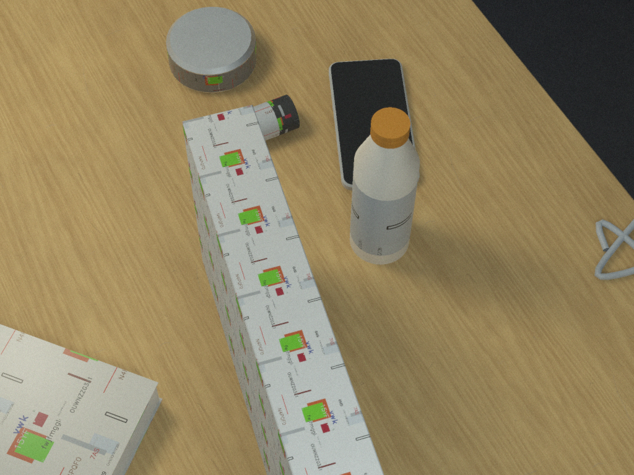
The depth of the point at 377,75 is 113 centimetres.
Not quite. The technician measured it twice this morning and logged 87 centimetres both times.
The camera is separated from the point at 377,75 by 87 centimetres.
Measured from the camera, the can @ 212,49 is 85 centimetres away.
